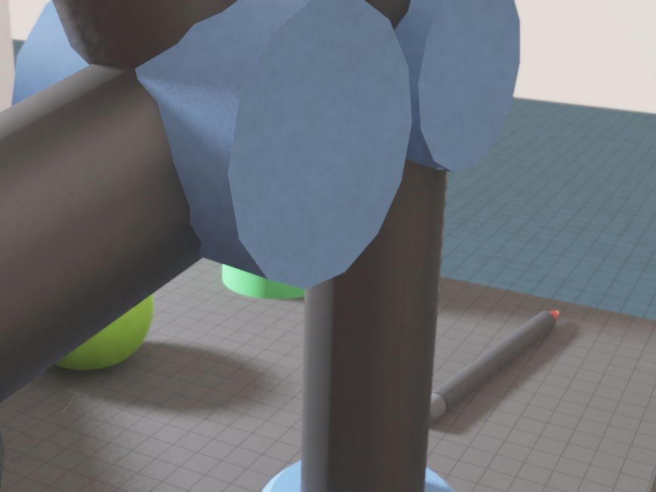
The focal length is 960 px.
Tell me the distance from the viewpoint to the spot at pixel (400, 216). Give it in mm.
Roughly 262 mm.
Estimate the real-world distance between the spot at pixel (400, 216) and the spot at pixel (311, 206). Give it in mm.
Roughly 94 mm.
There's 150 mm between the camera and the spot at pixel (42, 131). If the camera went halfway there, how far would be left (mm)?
75 mm.
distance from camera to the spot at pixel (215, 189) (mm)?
Roughly 153 mm.
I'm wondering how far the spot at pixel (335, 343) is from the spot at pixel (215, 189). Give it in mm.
Roughly 129 mm.
